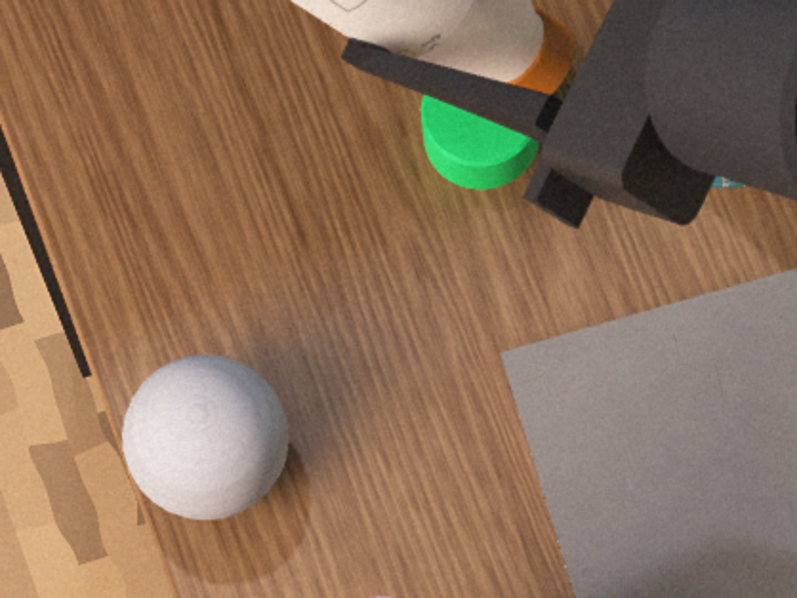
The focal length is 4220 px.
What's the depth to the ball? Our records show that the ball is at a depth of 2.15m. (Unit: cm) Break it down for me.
Distance = 215.0 cm (from the question)
There's nothing to calculate: the depth is 215.0 cm.
